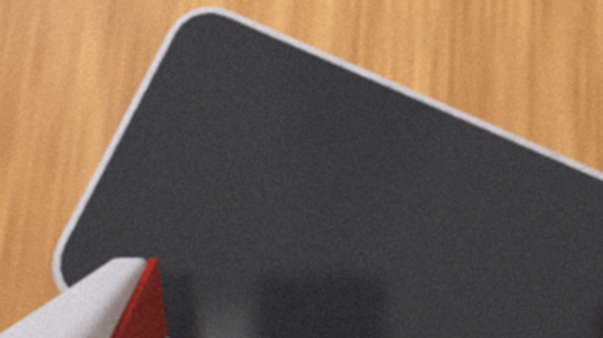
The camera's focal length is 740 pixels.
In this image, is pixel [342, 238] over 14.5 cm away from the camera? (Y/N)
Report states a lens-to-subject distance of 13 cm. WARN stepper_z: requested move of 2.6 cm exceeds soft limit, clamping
N

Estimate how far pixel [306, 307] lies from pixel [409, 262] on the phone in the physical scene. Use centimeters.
2 cm

